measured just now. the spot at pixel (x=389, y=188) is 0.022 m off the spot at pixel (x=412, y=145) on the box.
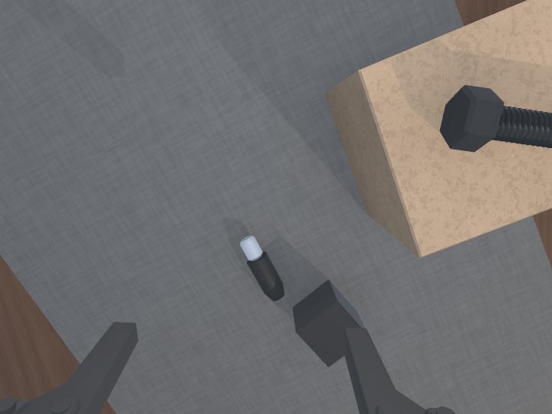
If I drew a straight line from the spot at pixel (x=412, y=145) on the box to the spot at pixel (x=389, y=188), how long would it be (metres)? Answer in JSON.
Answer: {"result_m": 0.022}
